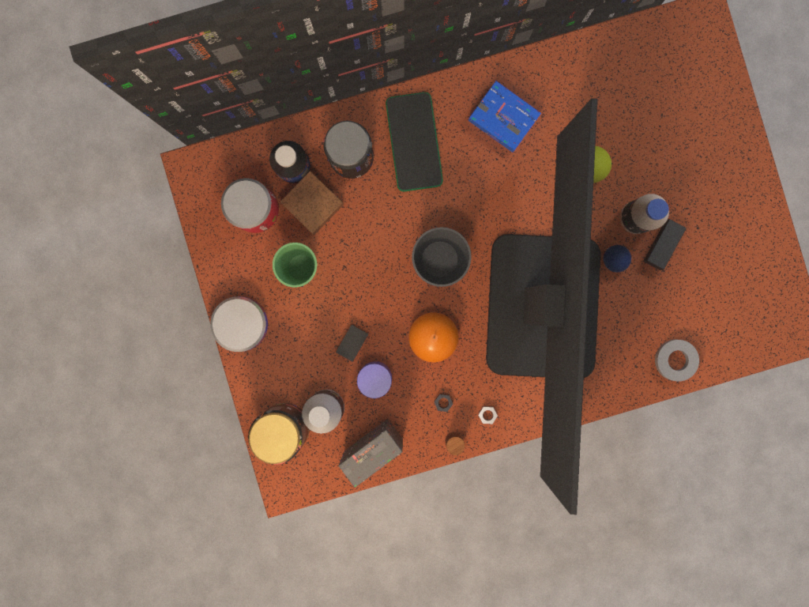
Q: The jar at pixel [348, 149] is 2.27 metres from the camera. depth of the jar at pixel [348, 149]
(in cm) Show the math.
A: Depth = 227.0 cm (your figure)
So the depth is 227.0 cm.
